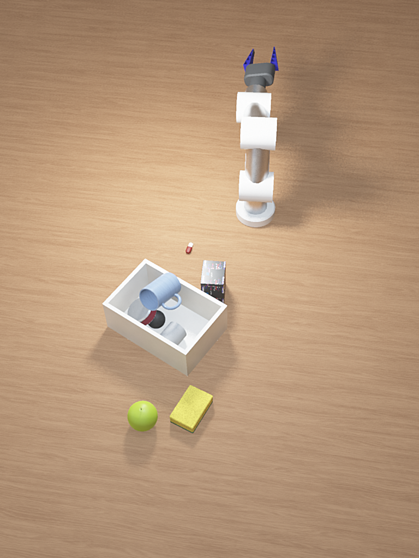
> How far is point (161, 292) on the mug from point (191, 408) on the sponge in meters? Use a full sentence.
Between point (161, 292) on the mug and point (191, 408) on the sponge, the distance is 0.34 m.
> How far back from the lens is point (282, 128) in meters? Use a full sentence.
The scene depth at point (282, 128) is 2.95 m.
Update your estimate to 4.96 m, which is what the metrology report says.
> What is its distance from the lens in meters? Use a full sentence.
Measured from the camera, point (282, 128) is 4.96 m away.
